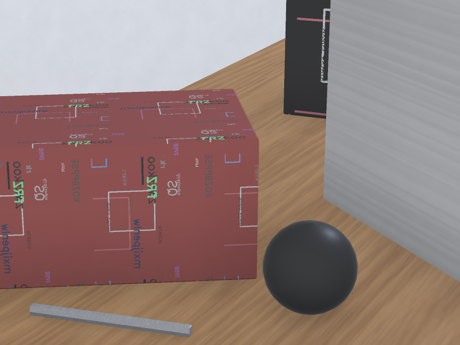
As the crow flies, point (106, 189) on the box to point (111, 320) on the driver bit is 60 mm.
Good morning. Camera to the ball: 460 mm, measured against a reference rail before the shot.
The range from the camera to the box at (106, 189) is 497 mm.
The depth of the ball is 460 mm.
